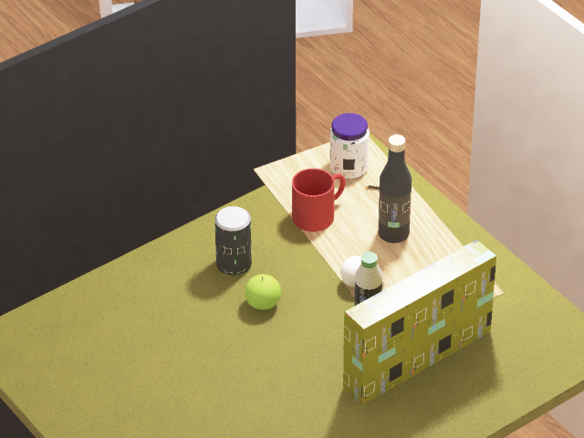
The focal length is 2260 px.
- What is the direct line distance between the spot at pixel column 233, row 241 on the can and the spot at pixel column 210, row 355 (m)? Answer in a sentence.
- That's roughly 0.22 metres.
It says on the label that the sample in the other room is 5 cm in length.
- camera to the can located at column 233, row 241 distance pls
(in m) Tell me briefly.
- Looks like 4.14 metres.
